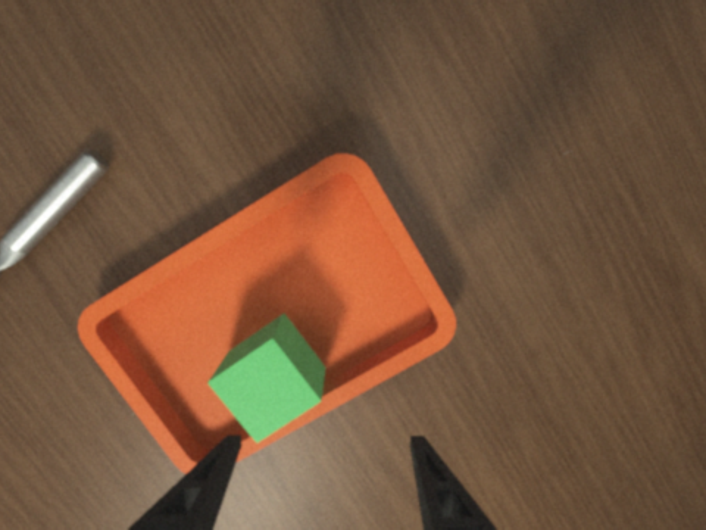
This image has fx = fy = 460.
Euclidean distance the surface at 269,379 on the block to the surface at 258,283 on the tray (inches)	2
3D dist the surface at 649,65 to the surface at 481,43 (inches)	3
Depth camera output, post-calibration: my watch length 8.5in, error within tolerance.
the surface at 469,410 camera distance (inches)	9
